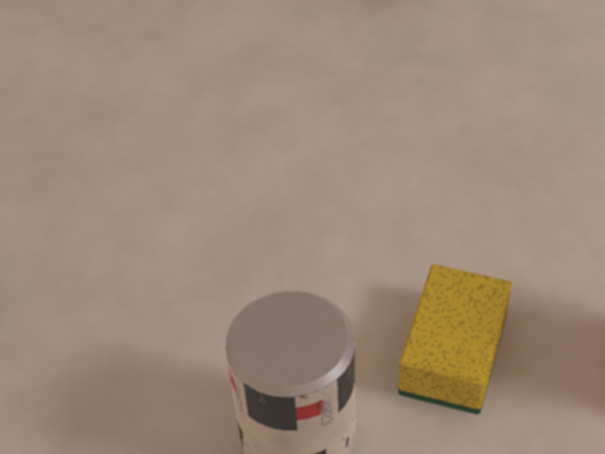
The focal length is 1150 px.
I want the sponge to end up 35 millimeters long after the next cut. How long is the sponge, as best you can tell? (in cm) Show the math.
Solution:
Depth ≈ 76.1 cm
Edges: (435, 404), (470, 272)
Apparent size = sqrt((470 - 435)^2 + (404 - 272)^2) = 137 px
True size = depth * apparent size / focal length = 76.1 * 137 / 1150 = 9.1 cm
